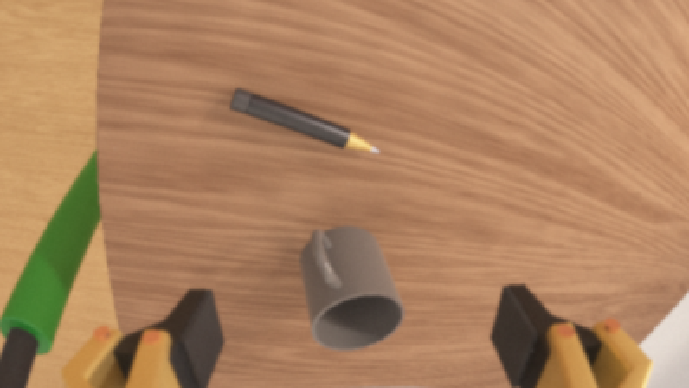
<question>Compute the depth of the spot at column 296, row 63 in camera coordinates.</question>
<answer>28.1cm</answer>
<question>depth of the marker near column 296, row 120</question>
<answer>29cm</answer>
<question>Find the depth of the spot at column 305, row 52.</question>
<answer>27.8cm</answer>
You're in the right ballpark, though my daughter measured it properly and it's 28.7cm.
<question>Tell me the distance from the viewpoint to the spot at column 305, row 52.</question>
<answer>28.7cm</answer>
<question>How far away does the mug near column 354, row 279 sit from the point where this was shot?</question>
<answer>33.3cm</answer>
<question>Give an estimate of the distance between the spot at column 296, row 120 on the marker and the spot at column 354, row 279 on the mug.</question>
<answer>14.9cm</answer>
